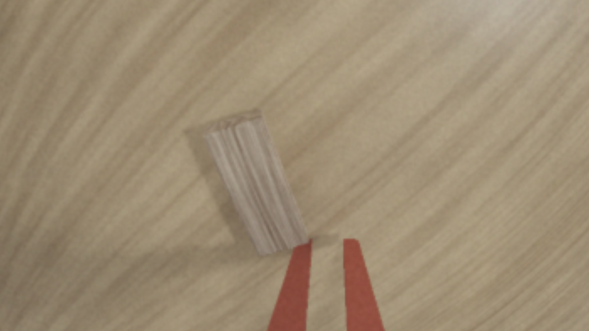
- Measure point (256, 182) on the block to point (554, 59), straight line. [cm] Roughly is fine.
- 13 cm
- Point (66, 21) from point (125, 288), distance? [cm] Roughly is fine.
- 12 cm
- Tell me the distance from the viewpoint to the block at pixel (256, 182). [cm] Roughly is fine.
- 12 cm
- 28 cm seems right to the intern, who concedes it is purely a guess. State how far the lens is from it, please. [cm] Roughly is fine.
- 12 cm
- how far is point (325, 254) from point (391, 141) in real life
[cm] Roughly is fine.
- 6 cm
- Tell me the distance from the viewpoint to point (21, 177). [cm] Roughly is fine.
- 13 cm
